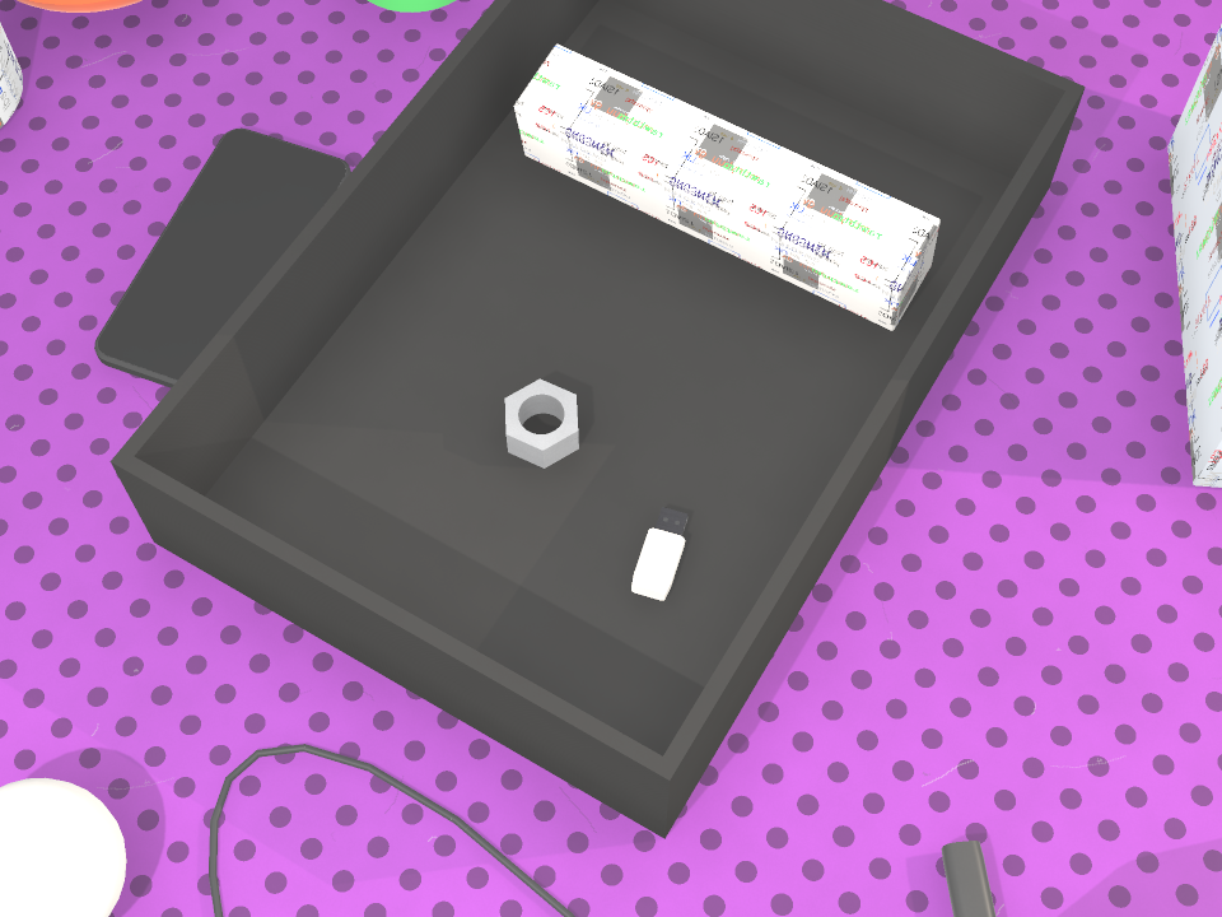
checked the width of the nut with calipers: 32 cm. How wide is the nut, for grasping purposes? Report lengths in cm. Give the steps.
32 cm can't be right, so I'll go by the picture.
Depth ≈ 76.9 cm
Opposite edges: (505, 425), (576, 422)
Size in the image = √((576 - 505)² + (425 - 422)²) = 71 px
Focal length ≈ 1730 px
Actual size = depth × size in the image / focal length = 76.9 × 71 / 1730 = 3.2 cm
